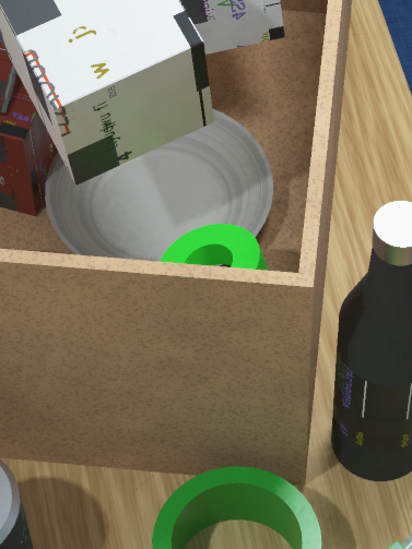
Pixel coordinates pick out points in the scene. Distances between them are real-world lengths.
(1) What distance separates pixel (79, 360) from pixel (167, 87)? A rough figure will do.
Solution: around 16 cm
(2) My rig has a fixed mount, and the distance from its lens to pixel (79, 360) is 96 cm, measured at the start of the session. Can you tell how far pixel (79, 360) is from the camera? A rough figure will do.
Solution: 96 cm
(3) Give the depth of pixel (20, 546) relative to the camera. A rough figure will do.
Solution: around 95 cm
